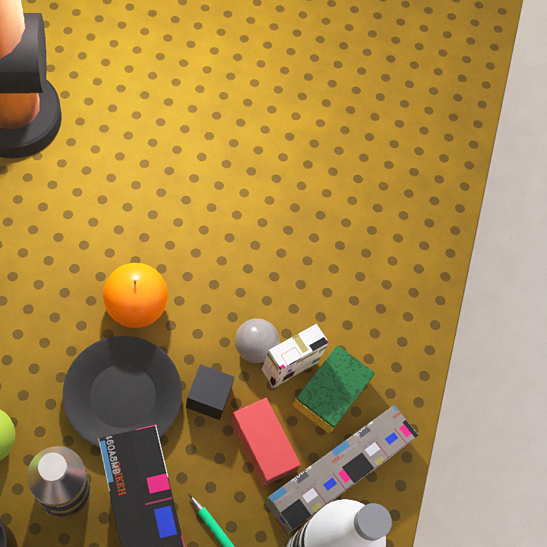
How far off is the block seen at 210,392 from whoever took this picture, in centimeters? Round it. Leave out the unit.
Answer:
109
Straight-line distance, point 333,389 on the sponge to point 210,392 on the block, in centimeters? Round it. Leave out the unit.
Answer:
15
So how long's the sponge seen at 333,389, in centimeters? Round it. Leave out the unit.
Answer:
10
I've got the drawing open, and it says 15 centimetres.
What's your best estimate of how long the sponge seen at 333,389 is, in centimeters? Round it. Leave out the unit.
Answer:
15
